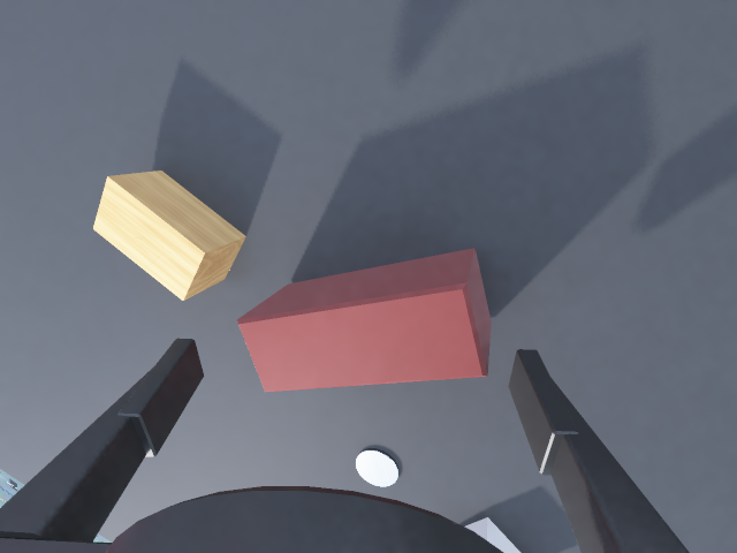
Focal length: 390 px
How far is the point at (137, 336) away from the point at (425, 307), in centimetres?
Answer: 18.9 centimetres
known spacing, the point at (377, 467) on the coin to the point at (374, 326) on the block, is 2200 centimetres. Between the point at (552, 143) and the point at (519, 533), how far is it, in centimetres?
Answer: 17.9 centimetres
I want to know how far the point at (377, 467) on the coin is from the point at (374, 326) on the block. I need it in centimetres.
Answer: 2200 centimetres can't be right. It looks like about 11 centimetres.
